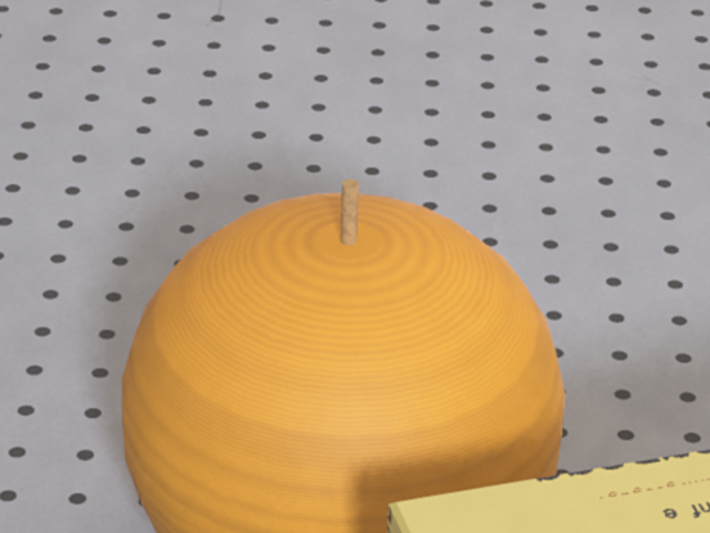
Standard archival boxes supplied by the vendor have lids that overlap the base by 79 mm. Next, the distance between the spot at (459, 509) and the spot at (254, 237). 72 mm
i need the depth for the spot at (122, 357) 492 mm
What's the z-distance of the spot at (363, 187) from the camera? 540 mm
